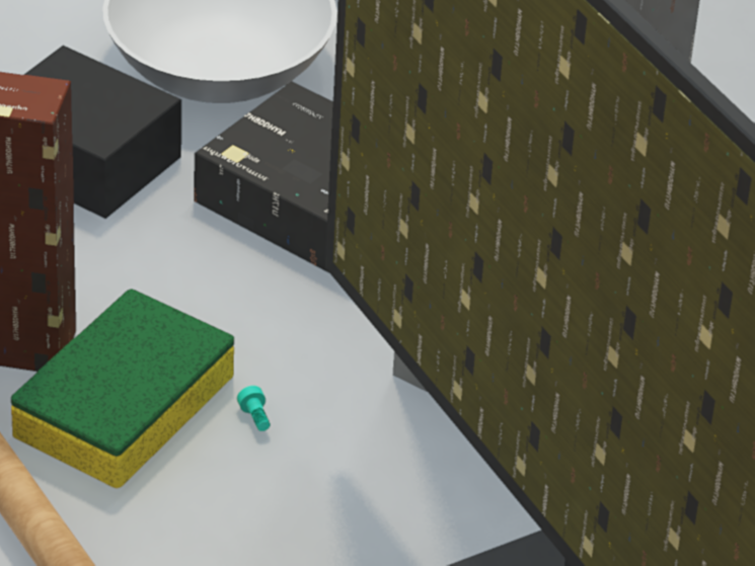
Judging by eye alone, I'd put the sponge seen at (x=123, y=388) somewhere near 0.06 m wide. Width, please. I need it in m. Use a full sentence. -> The span of the sponge seen at (x=123, y=388) from edge to edge is 0.08 m.
